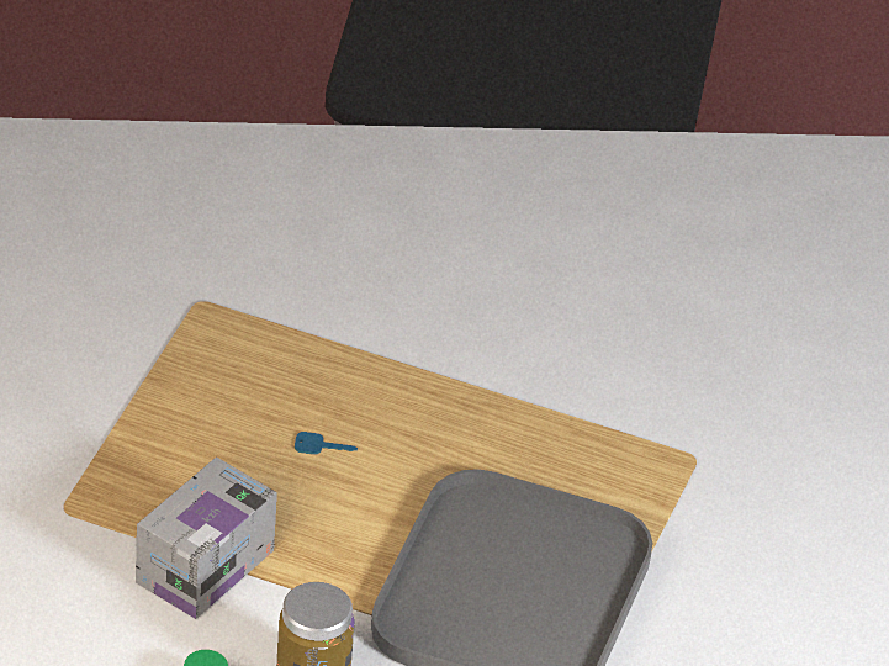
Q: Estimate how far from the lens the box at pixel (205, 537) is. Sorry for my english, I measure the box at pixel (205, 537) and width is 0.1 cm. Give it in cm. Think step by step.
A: 0.1 cm can't be right, so I'll go by the picture.
Actual size ≈ 10.2 cm
Endpoints: (170, 496), (241, 578)
Size in the image = √((241 - 170)² + (578 - 496)²) = 108 px
Focal length ≈ 4610 px
Depth = focal length × actual size / size in the image = 4610 × 10.2 / 108 = 435.4 cm
